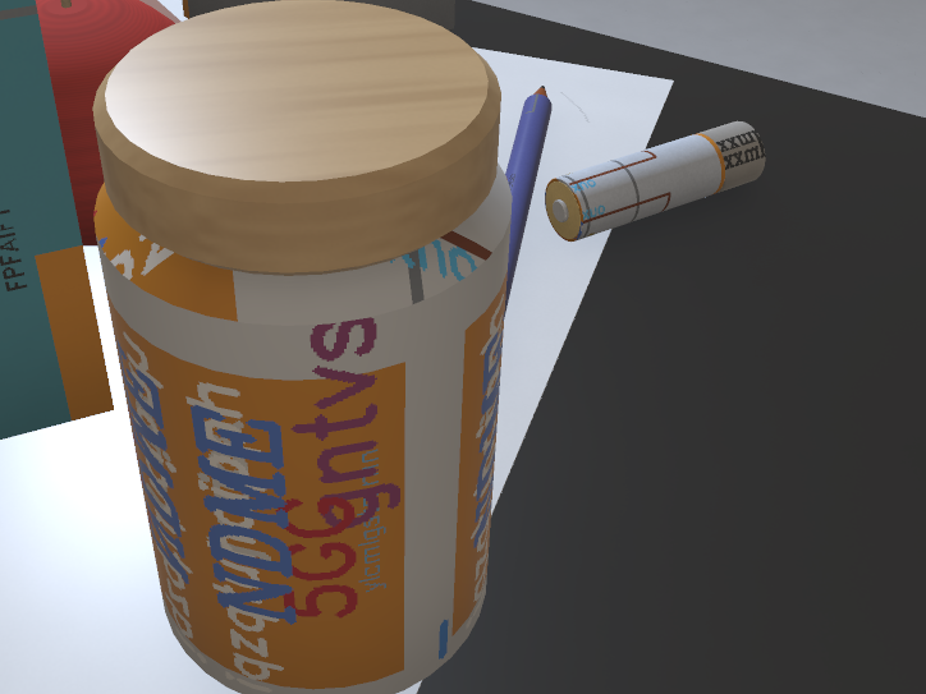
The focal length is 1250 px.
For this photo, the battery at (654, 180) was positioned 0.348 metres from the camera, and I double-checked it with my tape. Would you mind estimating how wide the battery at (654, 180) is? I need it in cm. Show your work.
Distance: about 34.8 cm (your figure)
Endpoints: (645, 150), (665, 210)
Apparent span = sqrt((665 - 645)^2 + (210 - 150)^2) = 63 px
True span = distance * apparent span / focal length = 34.8 * 63 / 1250 = 1.8 cm
